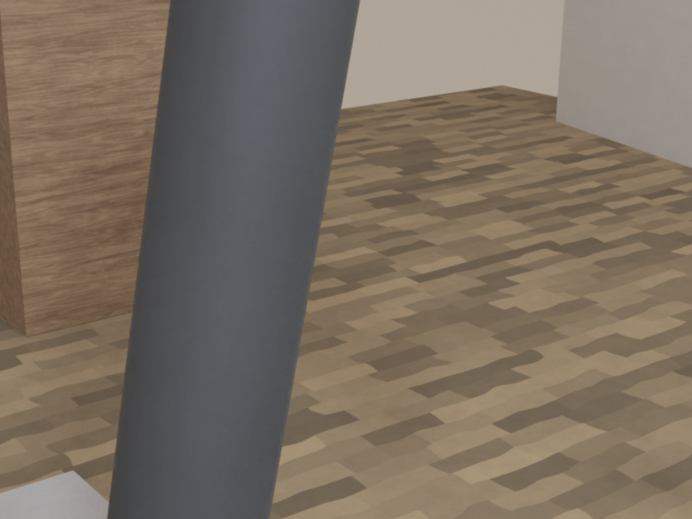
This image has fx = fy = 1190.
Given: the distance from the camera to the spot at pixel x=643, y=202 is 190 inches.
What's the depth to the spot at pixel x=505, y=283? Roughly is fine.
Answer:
153 inches
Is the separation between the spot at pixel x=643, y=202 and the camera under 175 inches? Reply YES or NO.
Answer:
NO
